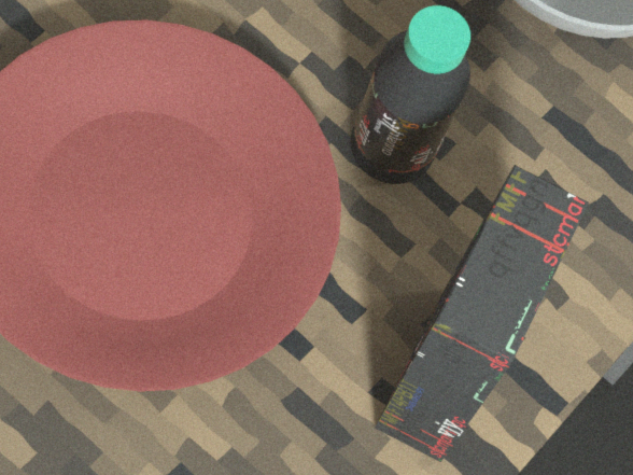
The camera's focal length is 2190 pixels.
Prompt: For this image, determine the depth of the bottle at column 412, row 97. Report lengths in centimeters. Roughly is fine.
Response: 107 cm.

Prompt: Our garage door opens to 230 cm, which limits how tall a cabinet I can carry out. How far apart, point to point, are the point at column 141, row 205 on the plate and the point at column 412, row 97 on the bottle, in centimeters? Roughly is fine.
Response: 16 cm.

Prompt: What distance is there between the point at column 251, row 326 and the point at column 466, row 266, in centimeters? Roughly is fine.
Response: 17 cm.

